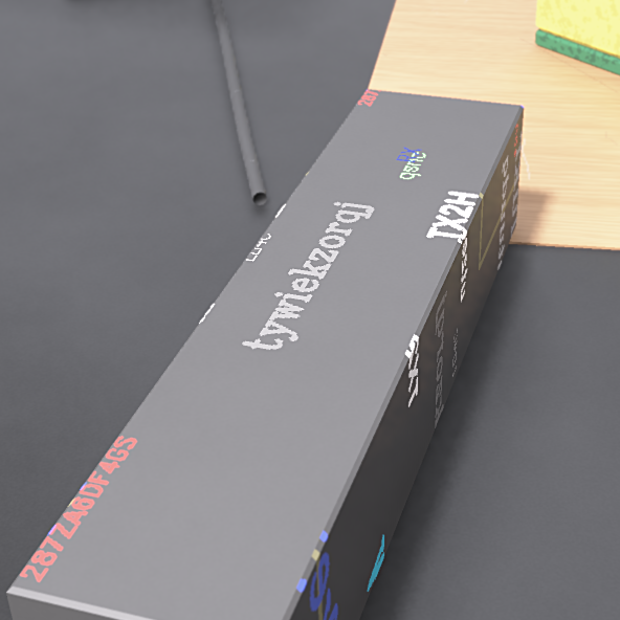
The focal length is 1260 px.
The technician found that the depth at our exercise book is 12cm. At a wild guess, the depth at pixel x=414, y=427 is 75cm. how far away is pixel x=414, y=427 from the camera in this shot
26.2cm
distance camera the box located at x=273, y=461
22.1cm
